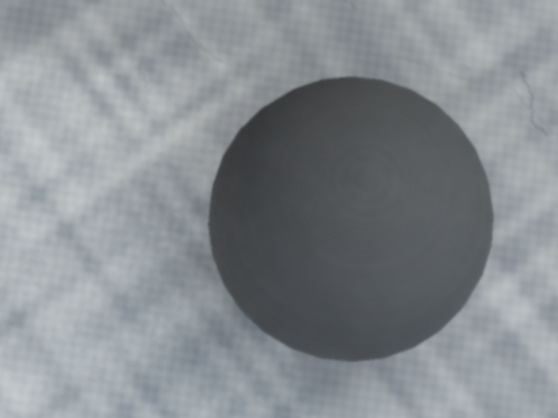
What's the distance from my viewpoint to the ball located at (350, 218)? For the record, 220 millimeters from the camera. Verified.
From what you told me, 220 millimeters.

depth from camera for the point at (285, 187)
The camera is 222 millimeters from the point at (285, 187).

